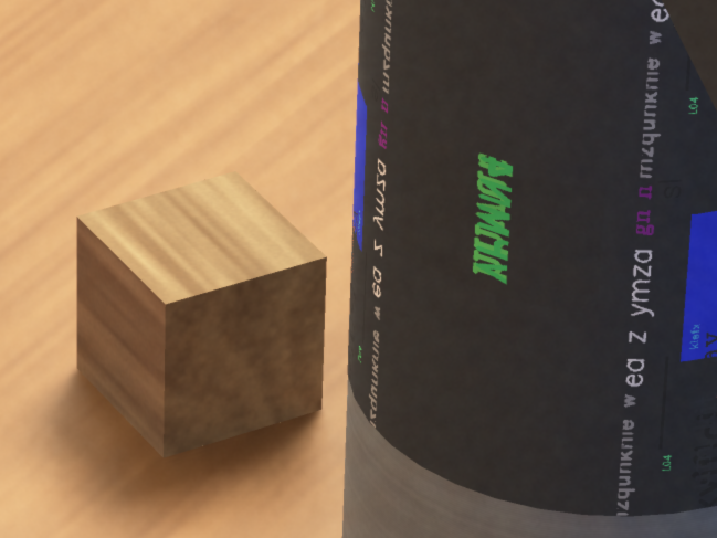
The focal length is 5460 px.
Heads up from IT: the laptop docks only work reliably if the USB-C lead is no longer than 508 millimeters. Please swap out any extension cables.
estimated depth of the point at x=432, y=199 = 774 millimeters
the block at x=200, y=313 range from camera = 857 millimeters
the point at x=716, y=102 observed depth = 507 millimeters
